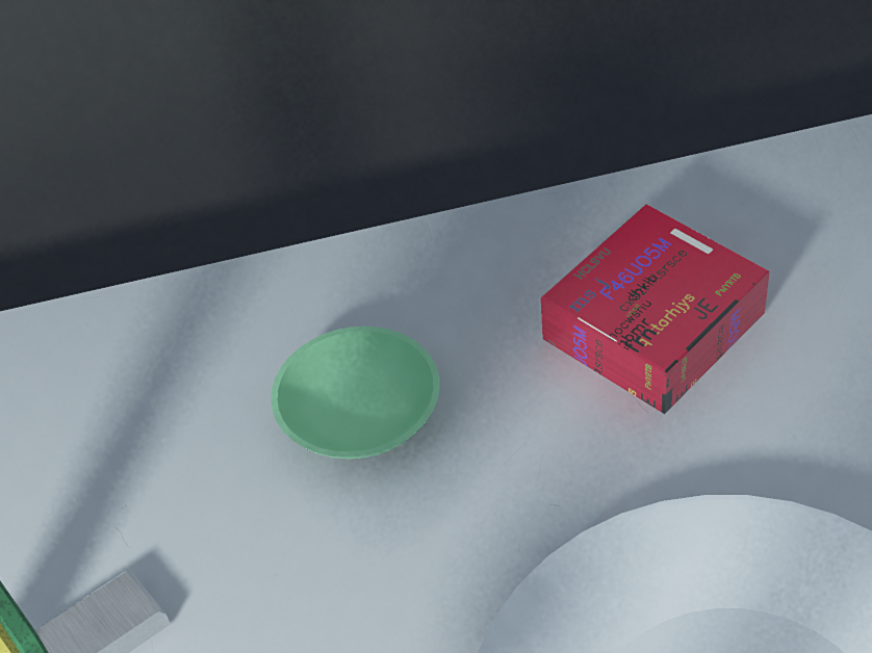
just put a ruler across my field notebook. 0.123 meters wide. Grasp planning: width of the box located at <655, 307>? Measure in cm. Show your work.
Distance from the camera: about 70.4 cm
Opposite edges: (583, 260), (727, 349)
Apparent span = sqrt((727 - 583)^2 + (349 - 260)^2) = 169 px
Focal length: about 1480 px
Physical span = distance from the camera * apparent span / focal length = 70.4 * 169 / 1480 = 8.0 cm
